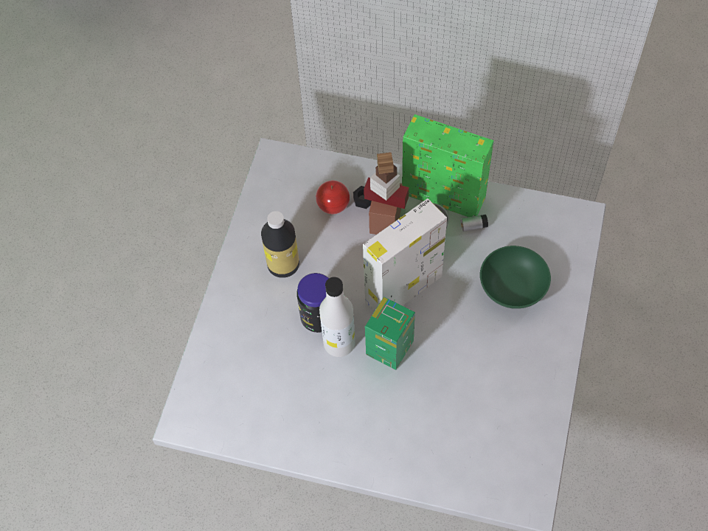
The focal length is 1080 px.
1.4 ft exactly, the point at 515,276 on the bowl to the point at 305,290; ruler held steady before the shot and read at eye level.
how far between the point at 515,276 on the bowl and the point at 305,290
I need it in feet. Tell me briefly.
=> Based on your figure, 1.4 ft.
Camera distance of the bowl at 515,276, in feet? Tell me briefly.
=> The camera is 6.9 ft from the bowl at 515,276.
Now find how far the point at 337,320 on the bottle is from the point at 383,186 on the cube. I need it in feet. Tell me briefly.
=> It comes to 1 ft.
